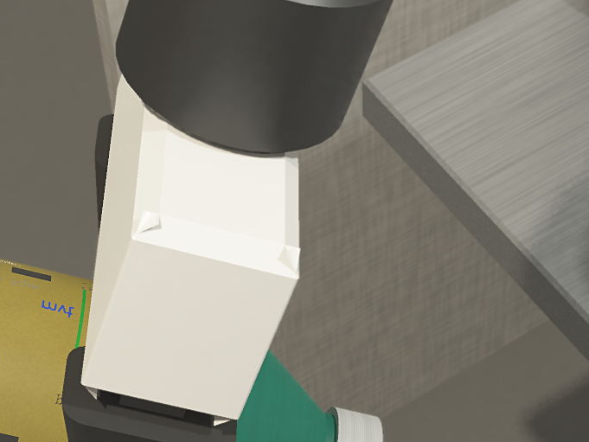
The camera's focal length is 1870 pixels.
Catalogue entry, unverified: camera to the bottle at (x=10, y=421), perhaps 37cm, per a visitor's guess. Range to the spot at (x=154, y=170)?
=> 42cm
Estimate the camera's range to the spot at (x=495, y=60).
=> 87cm
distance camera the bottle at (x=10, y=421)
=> 48cm
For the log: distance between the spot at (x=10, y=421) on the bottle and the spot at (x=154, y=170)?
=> 10cm
